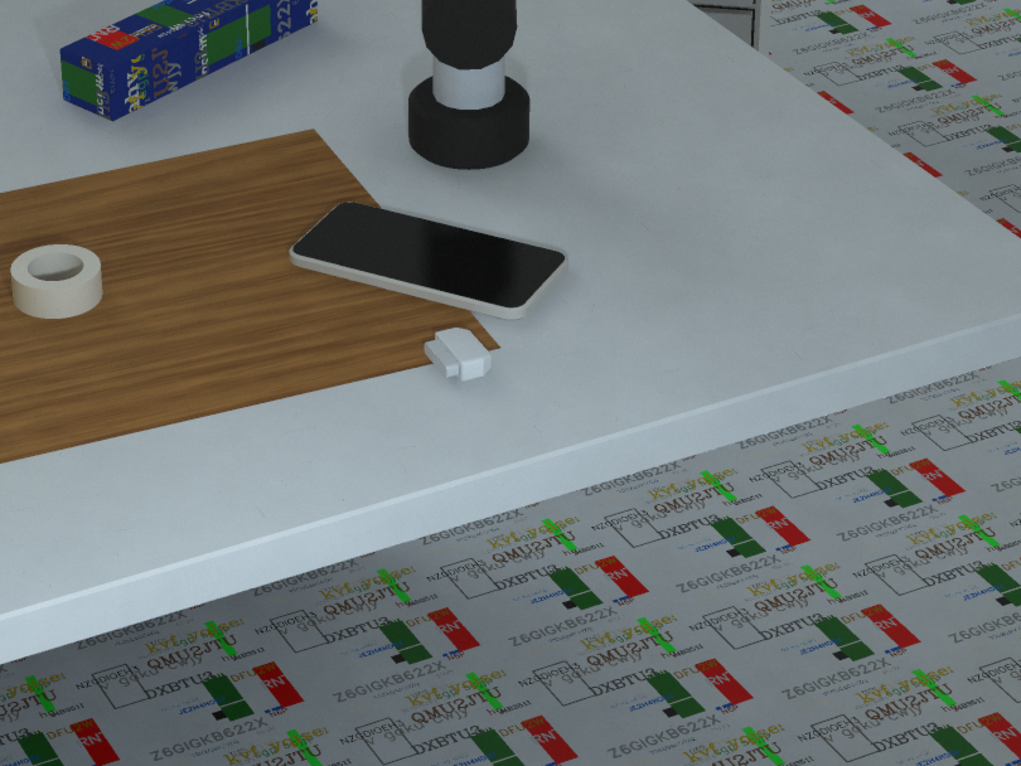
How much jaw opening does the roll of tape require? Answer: Roughly 0.05 m.
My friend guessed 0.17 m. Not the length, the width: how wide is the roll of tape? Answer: Roughly 0.05 m.
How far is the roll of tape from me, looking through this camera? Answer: Roughly 1.74 m.
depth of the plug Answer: Roughly 1.67 m.
